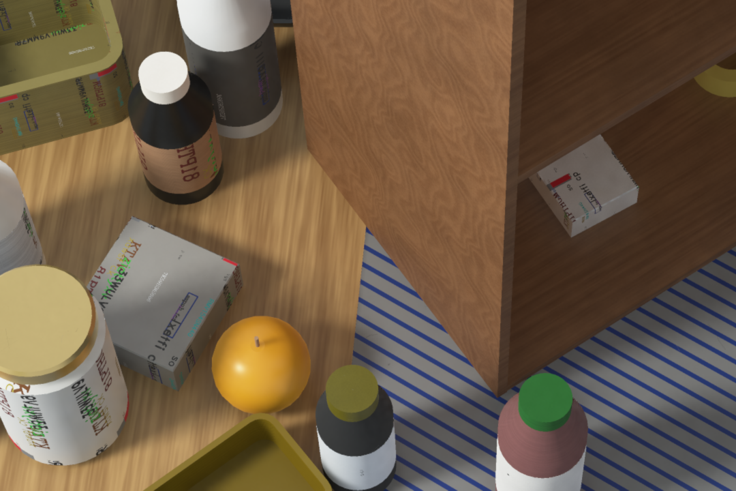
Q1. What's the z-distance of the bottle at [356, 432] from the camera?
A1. 1.27 meters

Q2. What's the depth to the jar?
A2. 1.25 meters

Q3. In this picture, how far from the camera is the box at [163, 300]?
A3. 1.38 meters

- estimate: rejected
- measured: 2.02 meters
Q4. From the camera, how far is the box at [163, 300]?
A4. 2.02 meters

